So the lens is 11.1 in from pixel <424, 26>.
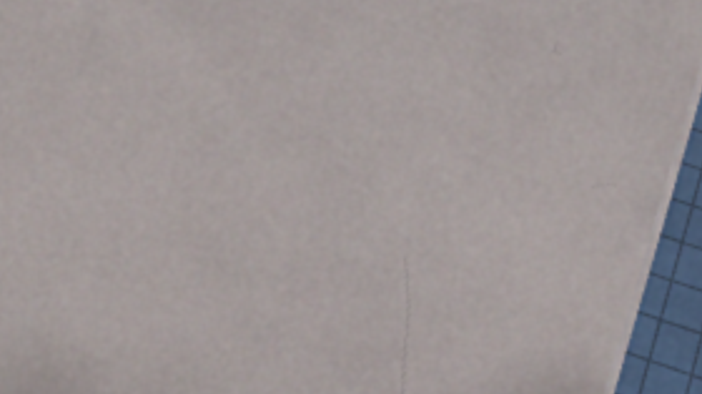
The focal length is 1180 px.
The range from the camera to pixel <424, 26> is 11.1 in.
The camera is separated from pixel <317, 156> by 10.6 in.
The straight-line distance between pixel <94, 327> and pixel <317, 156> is 2.3 in.
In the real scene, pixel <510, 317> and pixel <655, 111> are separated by 2.4 in, point to point.
